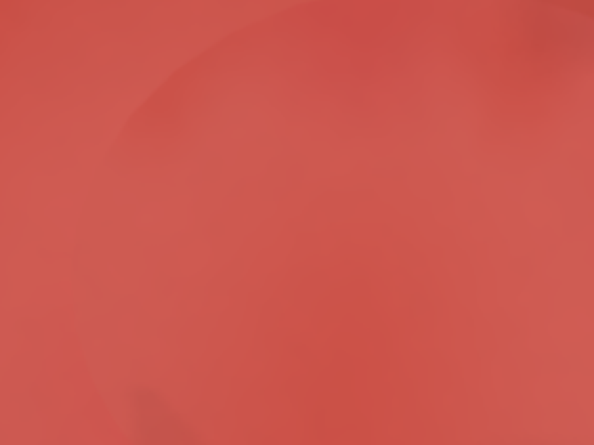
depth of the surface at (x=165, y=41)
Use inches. About 6.5 in from the camera.
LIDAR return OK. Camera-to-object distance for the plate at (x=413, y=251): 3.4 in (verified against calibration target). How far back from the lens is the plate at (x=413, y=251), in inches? It's 3.4 in away.
